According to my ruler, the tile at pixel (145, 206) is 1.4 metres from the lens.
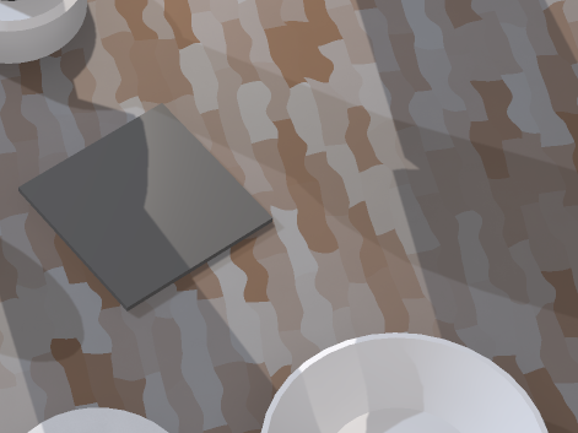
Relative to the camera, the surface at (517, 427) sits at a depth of 1.32 metres.
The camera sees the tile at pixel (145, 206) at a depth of 1.4 metres.
